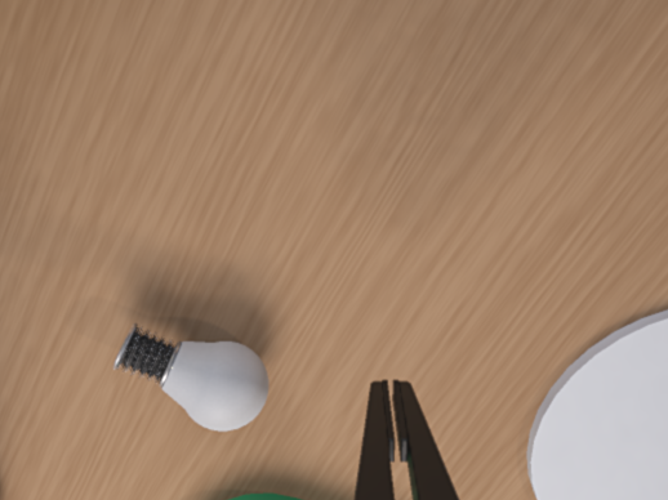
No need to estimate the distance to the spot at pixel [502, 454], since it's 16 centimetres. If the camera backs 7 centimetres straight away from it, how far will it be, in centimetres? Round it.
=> 23 centimetres
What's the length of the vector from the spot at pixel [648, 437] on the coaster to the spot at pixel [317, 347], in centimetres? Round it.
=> 9 centimetres
